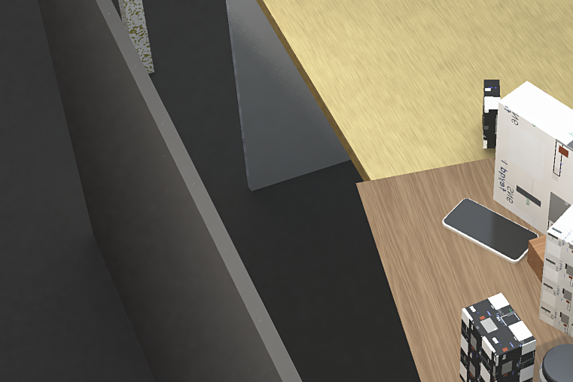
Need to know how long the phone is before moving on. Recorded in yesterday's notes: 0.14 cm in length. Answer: I think there's been a mix-up: it looks like 0.14 m, not 0.14 cm.
